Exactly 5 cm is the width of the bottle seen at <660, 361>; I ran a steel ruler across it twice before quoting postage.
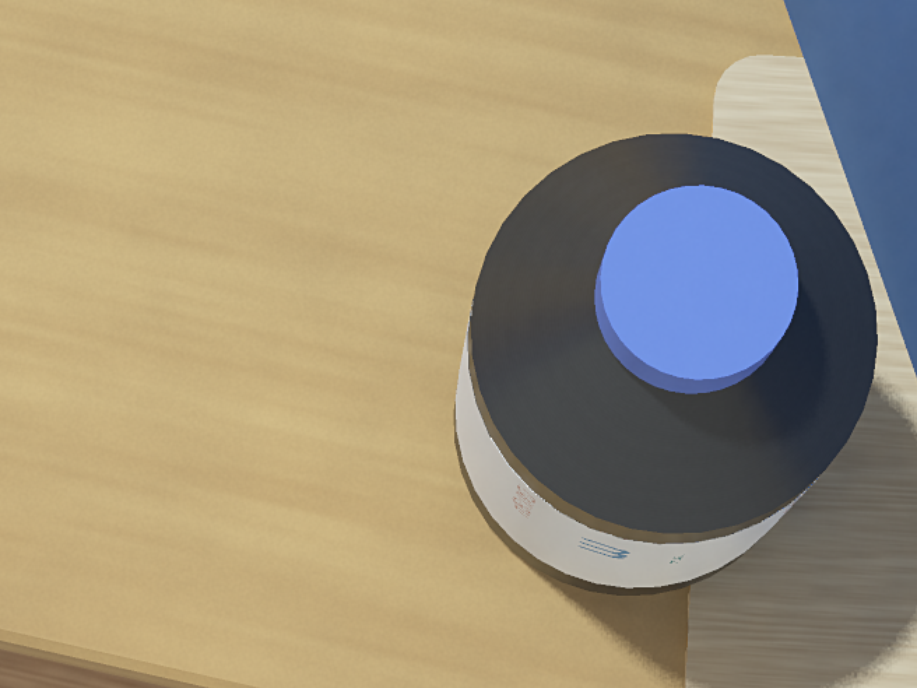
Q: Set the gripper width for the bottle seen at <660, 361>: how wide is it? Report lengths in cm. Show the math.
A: Real size = 5.0 cm (given)
No estimate is needed, so the answer is 5.0 cm.
